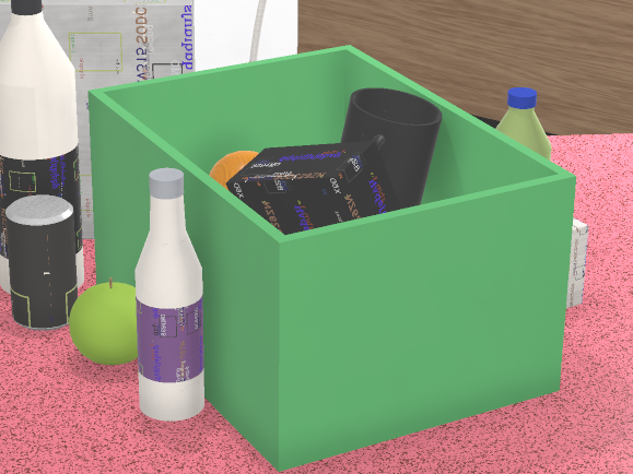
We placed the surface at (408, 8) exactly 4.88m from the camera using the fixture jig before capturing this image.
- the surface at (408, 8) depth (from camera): 4.88m
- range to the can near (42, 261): 1.77m
